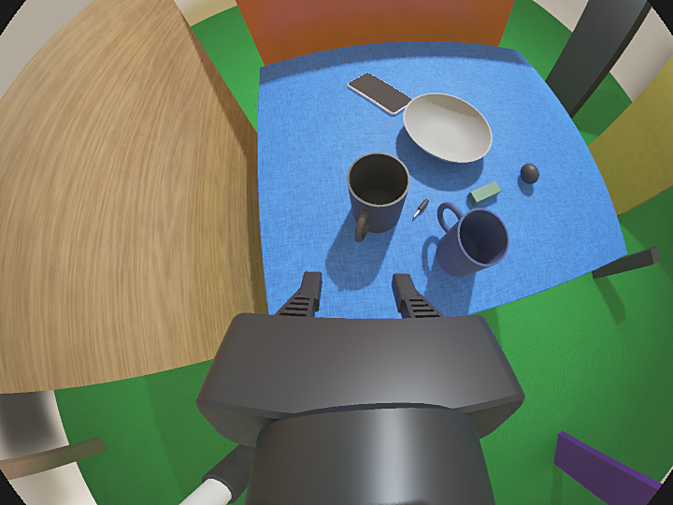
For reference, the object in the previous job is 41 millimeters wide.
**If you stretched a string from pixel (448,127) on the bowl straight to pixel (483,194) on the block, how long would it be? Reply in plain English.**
They're about 168 millimeters apart.

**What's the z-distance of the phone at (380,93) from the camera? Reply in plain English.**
Around 472 millimeters.

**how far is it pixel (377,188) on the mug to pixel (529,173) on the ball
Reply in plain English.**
Looks like 310 millimeters.

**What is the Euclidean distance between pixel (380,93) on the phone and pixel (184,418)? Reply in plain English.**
1962 millimeters

